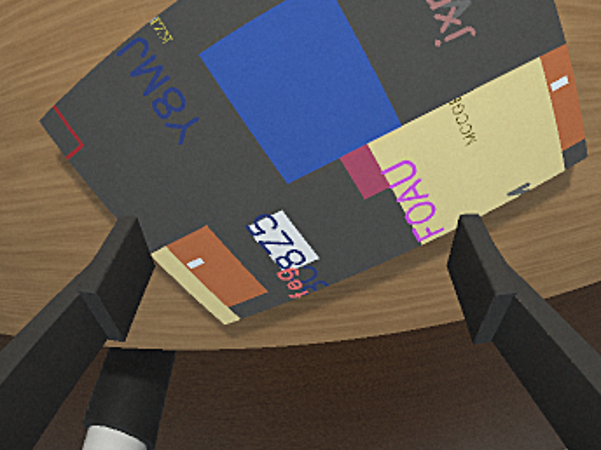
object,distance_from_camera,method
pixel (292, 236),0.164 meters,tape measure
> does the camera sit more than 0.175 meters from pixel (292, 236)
no
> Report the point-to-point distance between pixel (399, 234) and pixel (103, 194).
0.132 meters
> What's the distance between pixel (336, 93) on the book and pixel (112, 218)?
0.125 meters
